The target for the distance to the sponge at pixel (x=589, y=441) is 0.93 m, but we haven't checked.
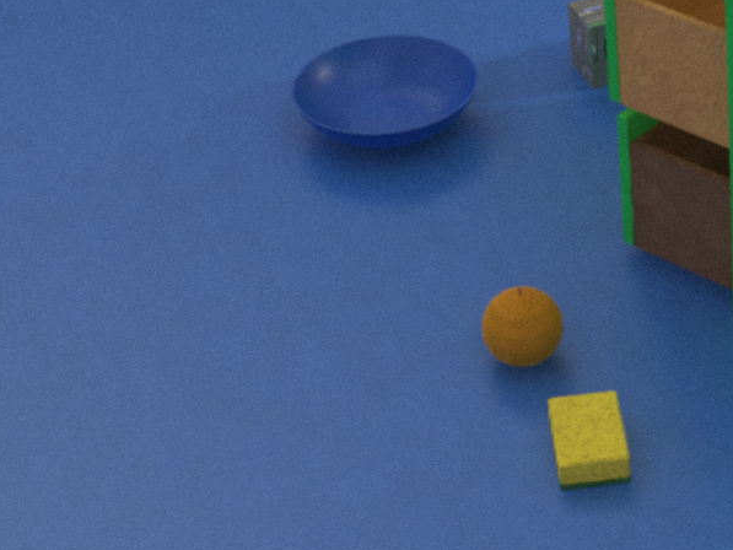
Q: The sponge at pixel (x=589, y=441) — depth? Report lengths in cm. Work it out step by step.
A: Physical span: about 6.2 cm
Edge pixels: (553, 445), (625, 436)
Span in pixels = sqrt((625 - 553)^2 + (445 - 436)^2) = 73 px
Focal length: about 2720 px
Depth = focal length * physical span / span in pixels = 2720 * 6.2 / 73 = 231.0 cm
